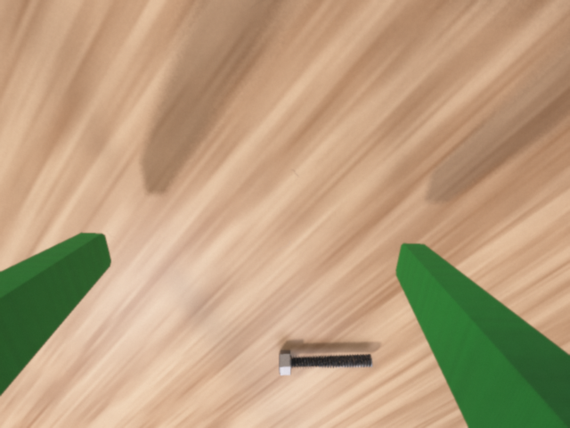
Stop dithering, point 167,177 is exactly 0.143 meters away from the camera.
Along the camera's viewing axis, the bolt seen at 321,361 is 0.184 meters out.
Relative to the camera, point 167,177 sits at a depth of 0.143 meters.
